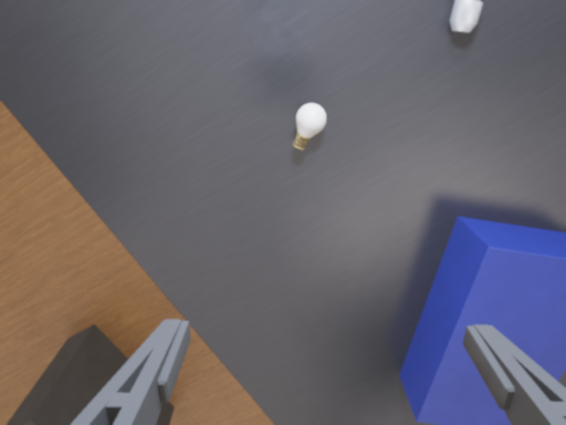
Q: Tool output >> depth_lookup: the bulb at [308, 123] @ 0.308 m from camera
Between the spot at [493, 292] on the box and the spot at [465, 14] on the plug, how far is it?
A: 0.217 m.
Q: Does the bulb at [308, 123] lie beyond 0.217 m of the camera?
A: Yes.
